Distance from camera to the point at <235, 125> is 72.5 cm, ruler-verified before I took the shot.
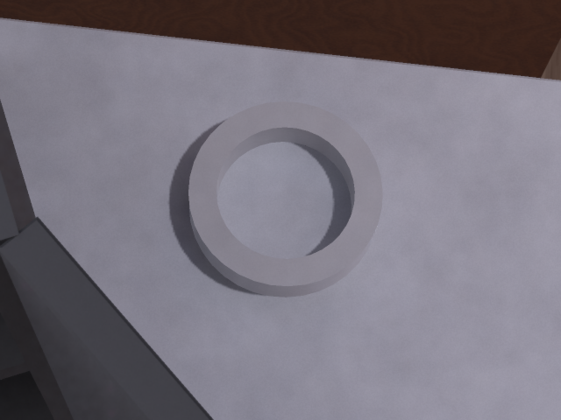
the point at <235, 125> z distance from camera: 72.5 cm
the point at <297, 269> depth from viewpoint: 70.7 cm
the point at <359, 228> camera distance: 71.3 cm
